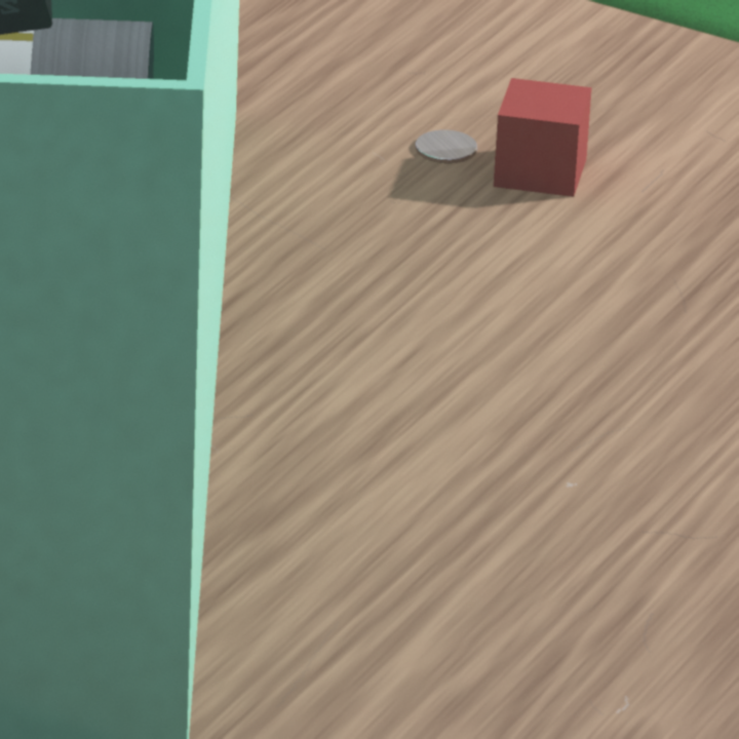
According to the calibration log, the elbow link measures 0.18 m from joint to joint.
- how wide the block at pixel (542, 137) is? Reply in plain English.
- It measures about 0.03 m.
